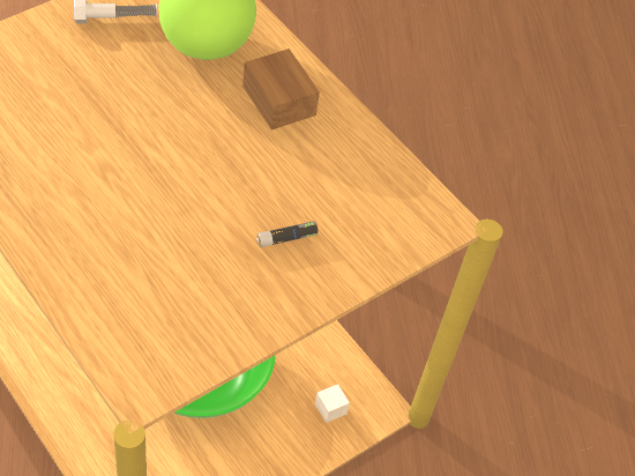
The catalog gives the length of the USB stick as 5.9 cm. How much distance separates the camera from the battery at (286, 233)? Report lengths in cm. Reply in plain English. The distance between the lens and the battery at (286, 233) is 83.2 cm.
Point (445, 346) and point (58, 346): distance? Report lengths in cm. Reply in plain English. The segment joining point (445, 346) and point (58, 346) has a length of 37.8 cm.
